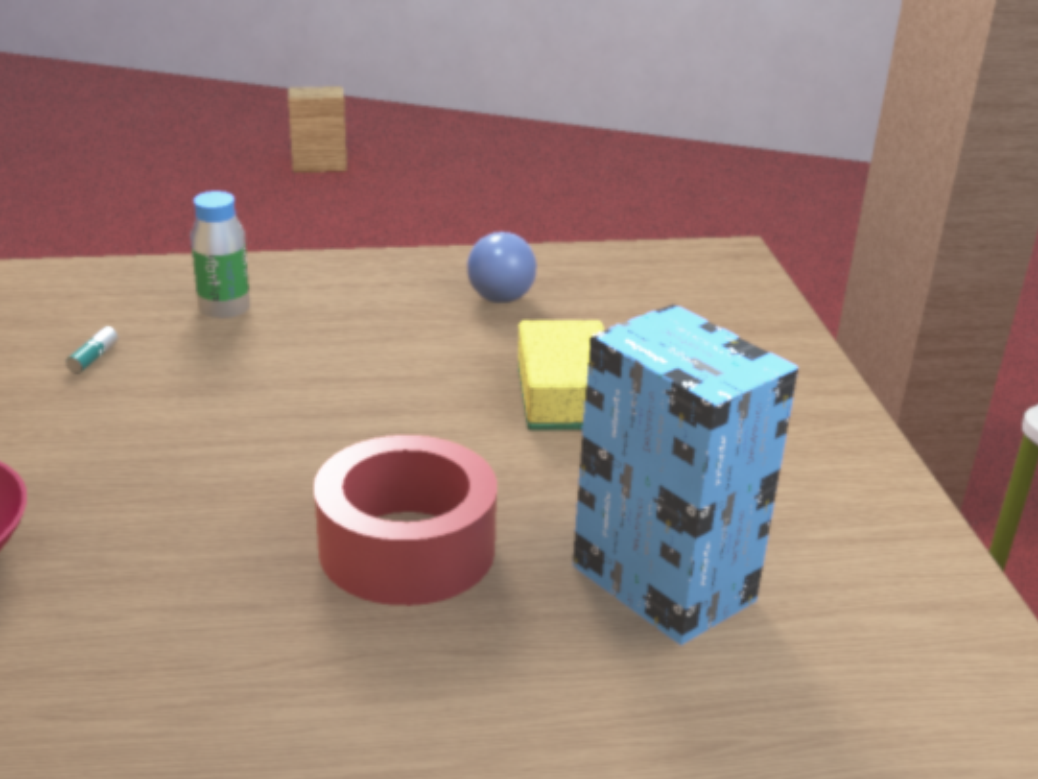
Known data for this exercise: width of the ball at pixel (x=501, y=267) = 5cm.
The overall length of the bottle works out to 9cm.
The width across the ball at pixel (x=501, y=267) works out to 5cm.
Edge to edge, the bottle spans 4cm.
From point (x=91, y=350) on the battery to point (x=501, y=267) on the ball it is 29cm.
